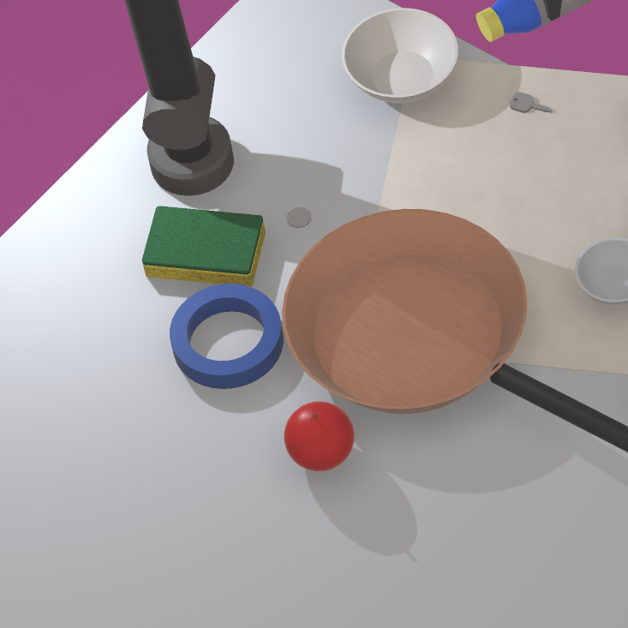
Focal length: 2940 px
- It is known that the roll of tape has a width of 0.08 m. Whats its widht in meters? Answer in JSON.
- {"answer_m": 0.08}
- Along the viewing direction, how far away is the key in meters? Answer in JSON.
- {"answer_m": 2.25}
